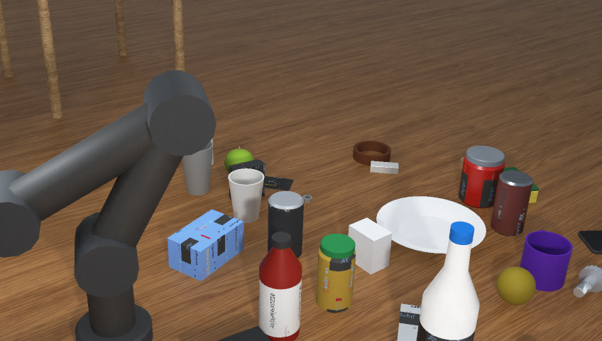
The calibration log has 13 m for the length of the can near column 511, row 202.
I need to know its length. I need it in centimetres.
That 13 m doesn't fit this picture. I'd estimate 13.4 centimeters.

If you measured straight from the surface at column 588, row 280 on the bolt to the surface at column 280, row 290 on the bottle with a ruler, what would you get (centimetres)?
57.3 centimeters.

